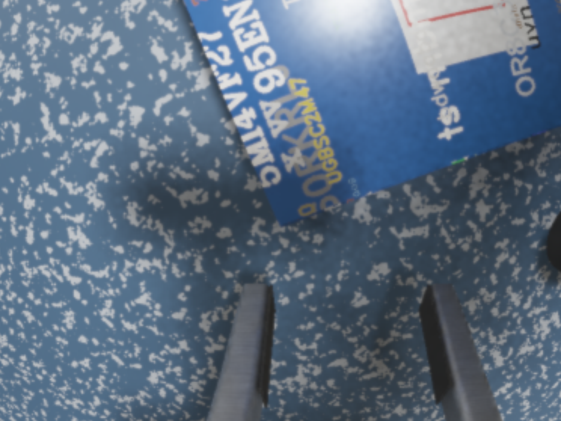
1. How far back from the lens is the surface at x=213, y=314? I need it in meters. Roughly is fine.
The camera is 0.13 m from the surface at x=213, y=314.
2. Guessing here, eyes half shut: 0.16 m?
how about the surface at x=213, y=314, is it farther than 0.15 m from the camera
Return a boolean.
False
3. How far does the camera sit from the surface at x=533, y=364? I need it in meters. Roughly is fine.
About 0.14 m from the camera.
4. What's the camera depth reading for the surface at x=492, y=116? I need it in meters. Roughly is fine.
It's roughly 0.08 m from the lens.
